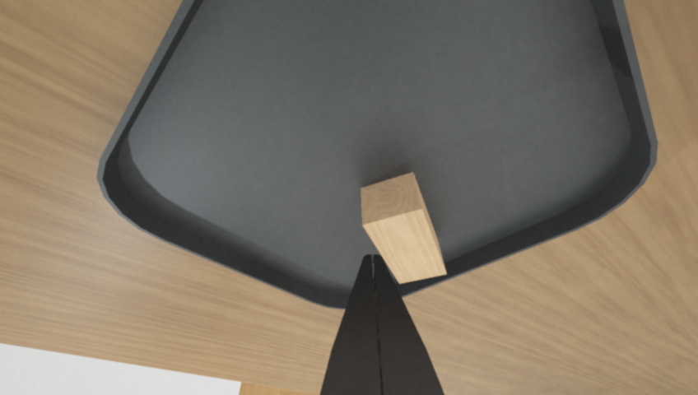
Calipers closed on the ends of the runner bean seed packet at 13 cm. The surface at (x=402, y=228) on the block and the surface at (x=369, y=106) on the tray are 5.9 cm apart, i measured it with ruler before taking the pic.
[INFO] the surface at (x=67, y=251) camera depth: 20.4 cm
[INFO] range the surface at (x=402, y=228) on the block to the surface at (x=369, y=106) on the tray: 5.9 cm
